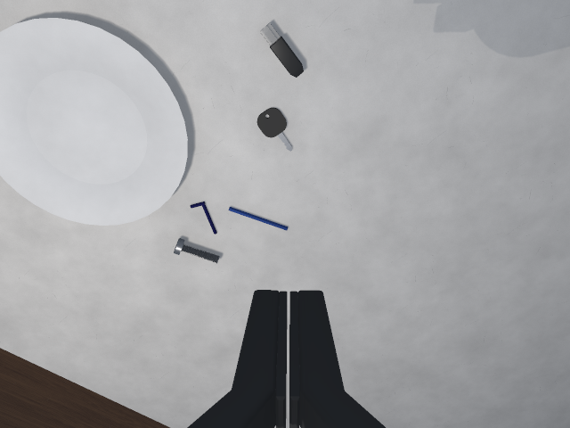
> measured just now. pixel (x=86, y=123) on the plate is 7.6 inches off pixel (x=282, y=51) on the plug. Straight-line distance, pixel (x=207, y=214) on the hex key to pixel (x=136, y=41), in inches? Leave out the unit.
6.8
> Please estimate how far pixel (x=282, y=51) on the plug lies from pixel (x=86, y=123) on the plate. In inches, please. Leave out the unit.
7.6
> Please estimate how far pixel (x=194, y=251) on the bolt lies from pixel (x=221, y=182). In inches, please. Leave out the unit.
3.4
